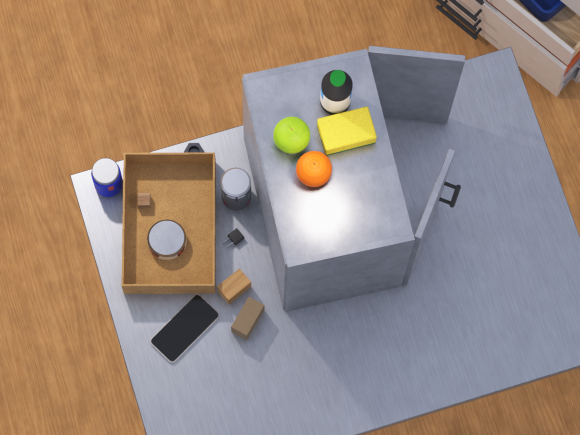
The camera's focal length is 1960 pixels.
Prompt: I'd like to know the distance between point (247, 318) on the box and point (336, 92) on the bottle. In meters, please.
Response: 0.61 m.

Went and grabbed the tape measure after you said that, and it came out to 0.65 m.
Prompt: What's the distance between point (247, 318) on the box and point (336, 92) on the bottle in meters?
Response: 0.65 m.

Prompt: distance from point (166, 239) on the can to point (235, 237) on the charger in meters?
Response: 0.16 m.

